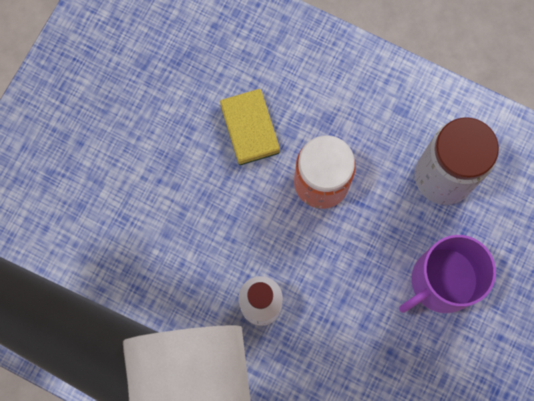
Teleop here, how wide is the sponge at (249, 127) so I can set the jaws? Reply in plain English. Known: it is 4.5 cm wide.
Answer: The answer is 4.5 cm.
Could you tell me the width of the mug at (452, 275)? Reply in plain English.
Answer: 8.6 cm
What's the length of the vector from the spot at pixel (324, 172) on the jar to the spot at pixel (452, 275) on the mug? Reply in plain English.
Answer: I get 18.3 cm.
